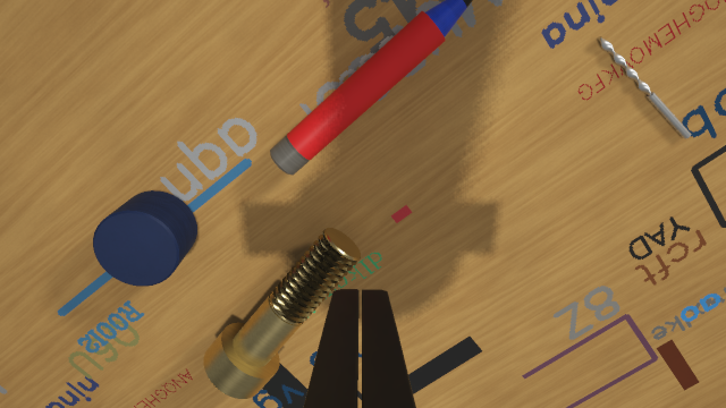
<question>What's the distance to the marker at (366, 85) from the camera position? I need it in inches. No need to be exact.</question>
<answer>The range from the camera to the marker at (366, 85) is 7 in.</answer>
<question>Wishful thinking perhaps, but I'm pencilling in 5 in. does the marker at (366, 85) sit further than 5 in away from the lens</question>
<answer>yes</answer>
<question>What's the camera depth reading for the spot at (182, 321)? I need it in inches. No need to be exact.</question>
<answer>The camera depth at the spot at (182, 321) is 9 in.</answer>
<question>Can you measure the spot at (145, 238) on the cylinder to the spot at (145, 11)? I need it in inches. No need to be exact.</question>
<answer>The vector from the spot at (145, 238) on the cylinder to the spot at (145, 11) has a length of 3 in.</answer>
